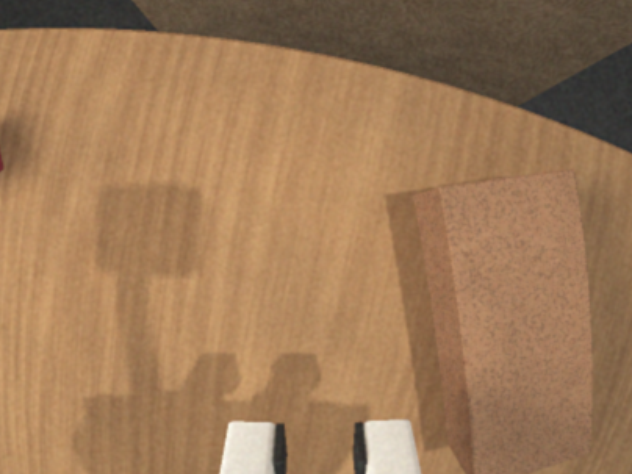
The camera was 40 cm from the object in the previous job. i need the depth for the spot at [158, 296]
Around 20 cm.
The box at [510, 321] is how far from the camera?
Around 15 cm.
